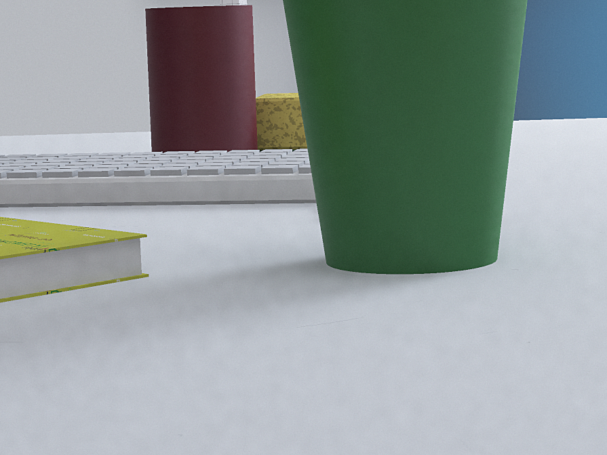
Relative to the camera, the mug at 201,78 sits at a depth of 95.9 cm.
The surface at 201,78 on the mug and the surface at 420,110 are 43.9 cm apart.
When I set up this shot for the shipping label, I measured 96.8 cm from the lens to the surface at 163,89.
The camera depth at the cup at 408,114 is 53.5 cm.
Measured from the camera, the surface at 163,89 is 96.8 cm away.
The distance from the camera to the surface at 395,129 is 53.7 cm.
